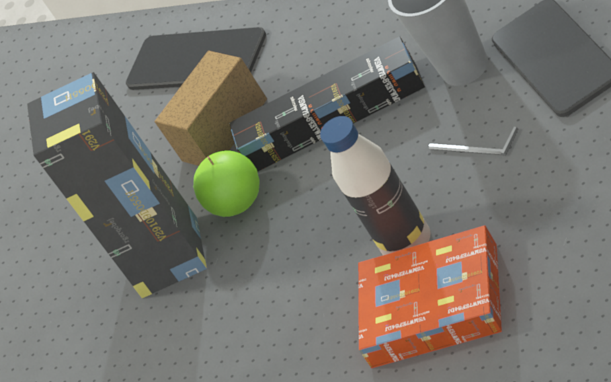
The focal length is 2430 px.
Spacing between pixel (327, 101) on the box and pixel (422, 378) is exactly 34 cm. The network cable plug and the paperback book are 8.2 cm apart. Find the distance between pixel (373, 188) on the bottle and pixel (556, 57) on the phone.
~25 cm
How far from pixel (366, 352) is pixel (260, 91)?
~39 cm
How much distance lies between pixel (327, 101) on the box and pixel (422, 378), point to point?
34 cm
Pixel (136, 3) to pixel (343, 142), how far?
~102 cm
